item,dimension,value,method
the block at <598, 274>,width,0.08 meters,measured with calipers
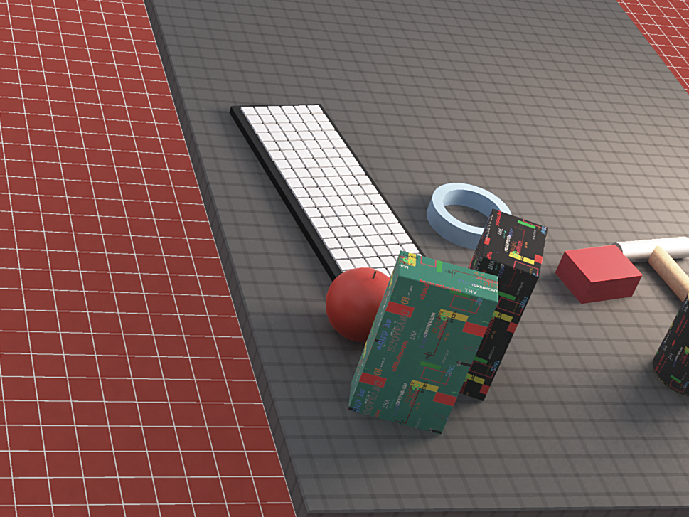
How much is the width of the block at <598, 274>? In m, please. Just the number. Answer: 0.08
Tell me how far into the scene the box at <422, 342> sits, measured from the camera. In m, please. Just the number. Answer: 1.26
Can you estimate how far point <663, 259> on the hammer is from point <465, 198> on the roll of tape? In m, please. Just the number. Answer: 0.22
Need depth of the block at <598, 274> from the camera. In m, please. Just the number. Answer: 1.52
